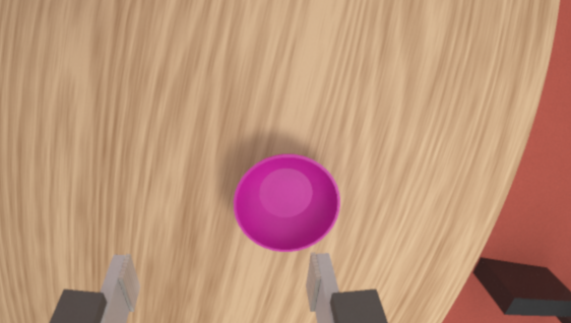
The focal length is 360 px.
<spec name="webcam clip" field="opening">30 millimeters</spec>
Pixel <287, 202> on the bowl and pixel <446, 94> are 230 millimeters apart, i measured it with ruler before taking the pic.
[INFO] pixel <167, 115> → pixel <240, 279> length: 234 millimeters
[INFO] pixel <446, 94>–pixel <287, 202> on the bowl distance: 230 millimeters
